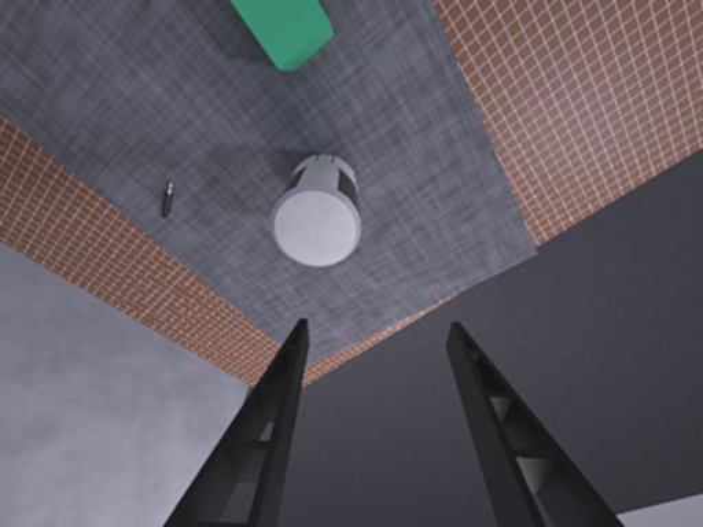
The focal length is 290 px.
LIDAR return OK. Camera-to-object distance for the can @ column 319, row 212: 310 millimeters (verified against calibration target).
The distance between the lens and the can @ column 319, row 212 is 310 millimeters.
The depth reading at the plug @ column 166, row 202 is 447 millimeters.
